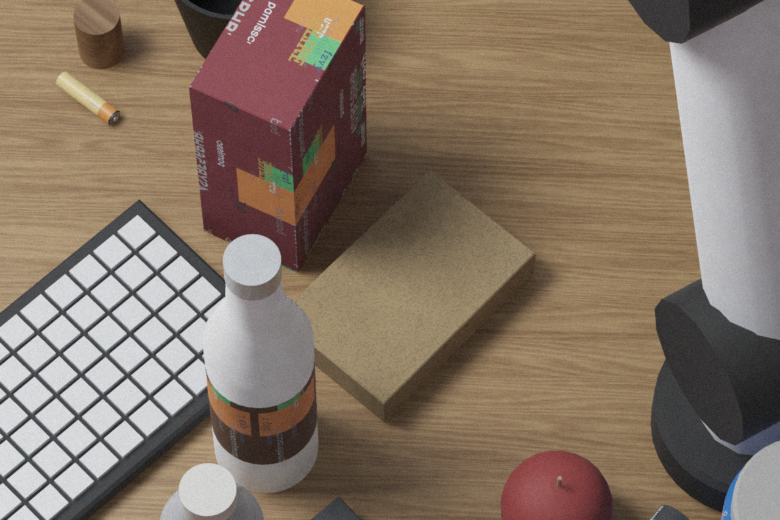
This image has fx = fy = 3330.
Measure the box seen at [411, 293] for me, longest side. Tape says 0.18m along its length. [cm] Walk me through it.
Real size = 18.0 cm, as given
No estimate is needed, so the answer is 18.0 cm.
